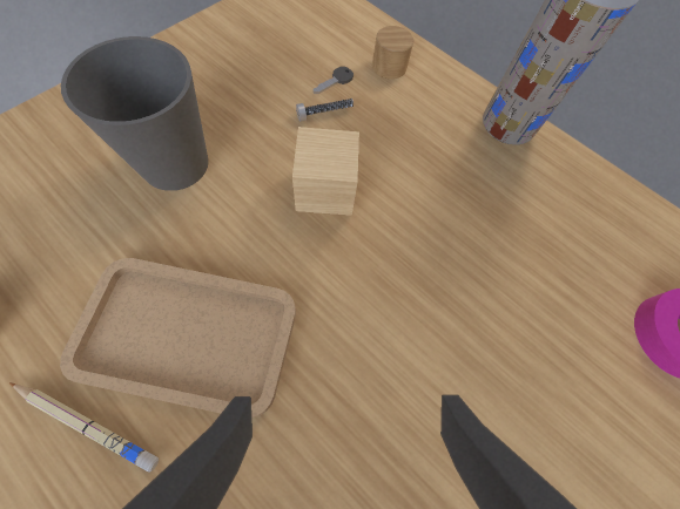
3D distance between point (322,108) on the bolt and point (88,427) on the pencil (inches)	11.9
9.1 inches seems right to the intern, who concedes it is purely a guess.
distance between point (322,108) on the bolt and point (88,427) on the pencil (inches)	11.9
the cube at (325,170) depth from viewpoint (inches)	10.6
